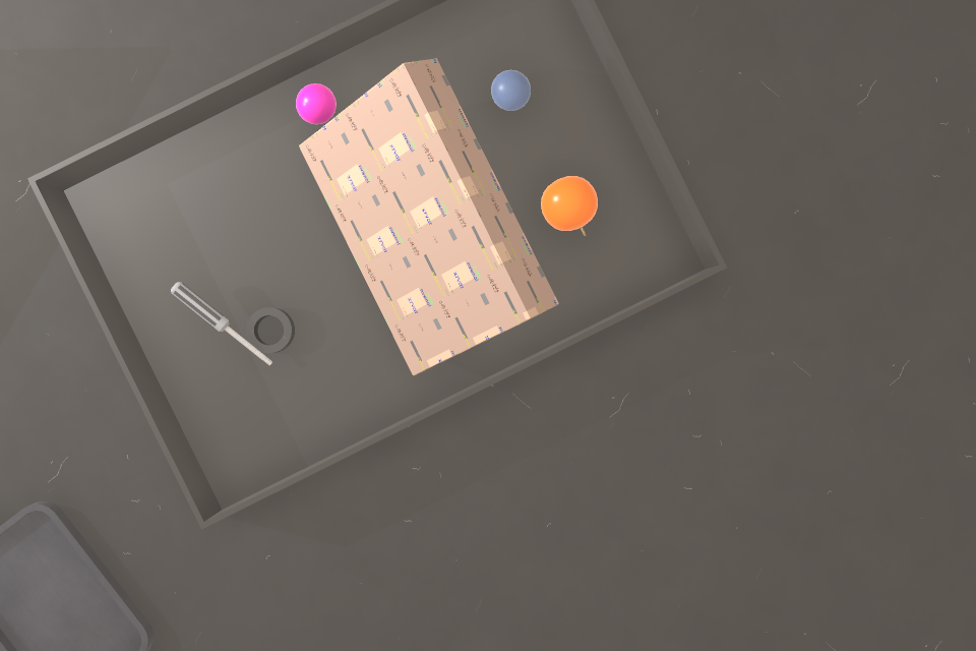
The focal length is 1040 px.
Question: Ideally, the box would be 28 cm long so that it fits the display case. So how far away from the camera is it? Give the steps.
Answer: Physical size ≈ 27.0 cm
Edge pixels: (364, 94), (486, 340)
Apparent size = √((486 - 364)² + (340 - 94)²) = 275 px
Depth = focal length × physical size / apparent size = 1040 × 27.0 / 275 = 102.1 cm
